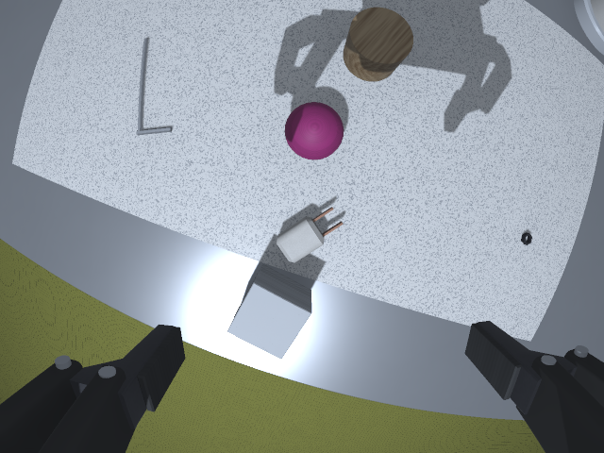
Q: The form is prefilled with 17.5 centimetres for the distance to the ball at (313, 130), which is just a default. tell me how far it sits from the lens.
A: Relative to the camera, the ball at (313, 130) sits at a depth of 18.7 centimetres.
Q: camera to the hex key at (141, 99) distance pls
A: The hex key at (141, 99) has a depth from the camera of 21.8 centimetres.
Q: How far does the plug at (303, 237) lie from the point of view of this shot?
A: In camera coordinates, the plug at (303, 237) has a depth of 21.9 centimetres.
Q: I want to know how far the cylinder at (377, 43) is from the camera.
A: The camera is separated from the cylinder at (377, 43) by 17.2 centimetres.
